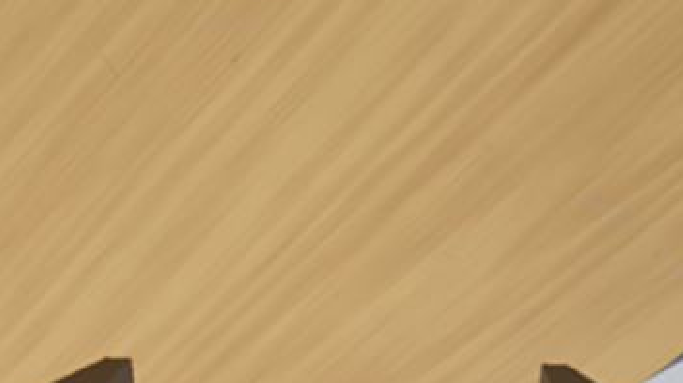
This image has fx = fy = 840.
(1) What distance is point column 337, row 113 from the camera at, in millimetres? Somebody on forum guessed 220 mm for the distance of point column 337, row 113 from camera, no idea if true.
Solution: 235 mm
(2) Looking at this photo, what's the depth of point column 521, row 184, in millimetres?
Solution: 242 mm
